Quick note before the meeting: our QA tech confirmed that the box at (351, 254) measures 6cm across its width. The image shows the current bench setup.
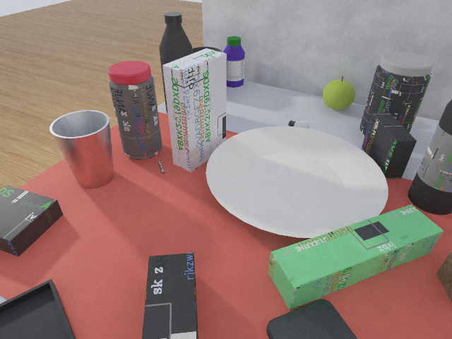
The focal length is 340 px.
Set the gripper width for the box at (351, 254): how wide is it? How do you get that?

Actual span = 6.0 cm (as stated)
There's nothing to calculate: the width is 6.0 cm.
